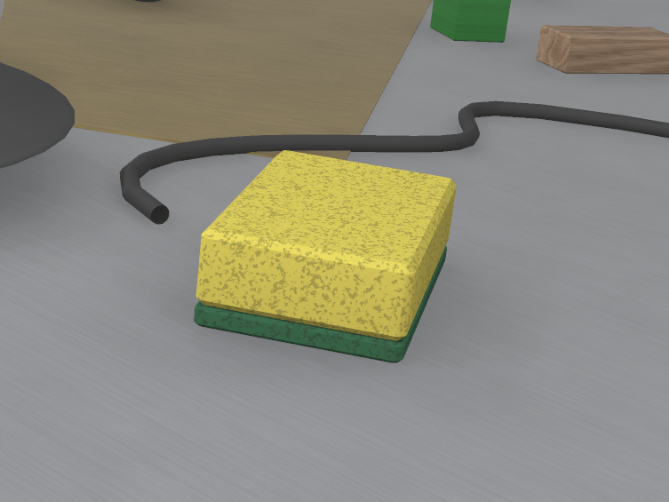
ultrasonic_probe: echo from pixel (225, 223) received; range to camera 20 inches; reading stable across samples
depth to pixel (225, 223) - 20 inches
